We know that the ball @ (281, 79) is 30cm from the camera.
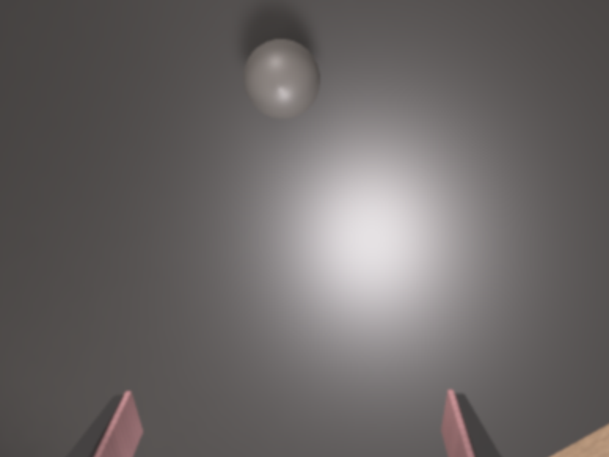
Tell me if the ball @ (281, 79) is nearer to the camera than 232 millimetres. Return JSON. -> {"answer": false}
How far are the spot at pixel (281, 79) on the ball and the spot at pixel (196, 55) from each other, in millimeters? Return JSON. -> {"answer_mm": 91}
